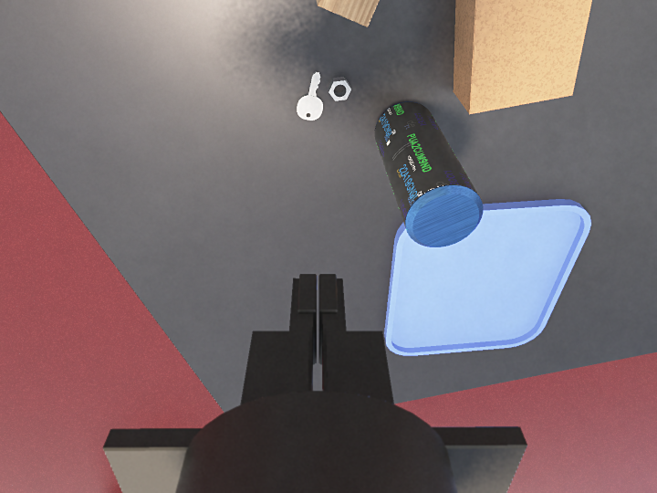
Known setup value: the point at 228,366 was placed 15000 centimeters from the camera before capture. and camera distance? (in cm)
It looks closer to 61.9 centimeters, so I'd double-check that 15000 centimeters.
